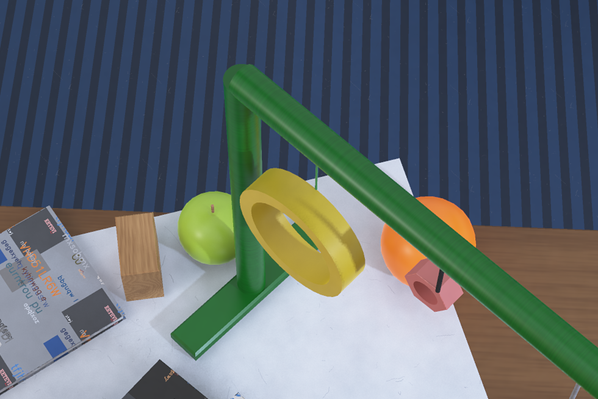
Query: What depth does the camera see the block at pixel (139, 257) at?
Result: 117.6 cm
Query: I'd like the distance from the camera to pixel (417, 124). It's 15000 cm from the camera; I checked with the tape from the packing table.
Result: About 221.4 cm, going by the photo. Is 15000 cm a typo?
